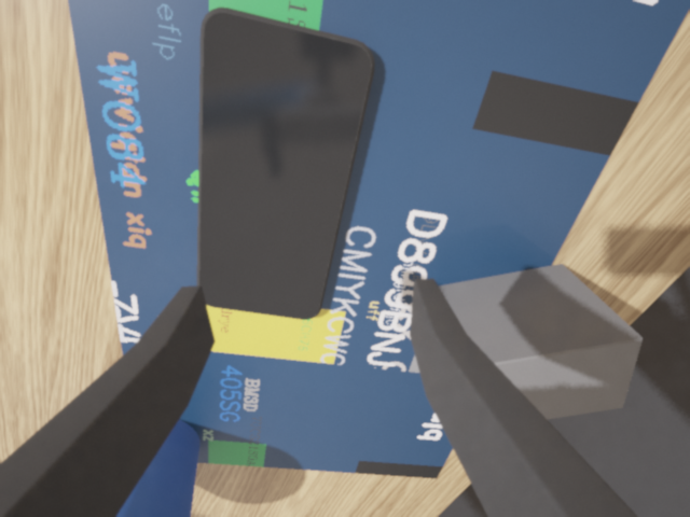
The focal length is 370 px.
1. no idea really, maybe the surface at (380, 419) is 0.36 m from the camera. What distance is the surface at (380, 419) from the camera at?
Around 0.287 m.
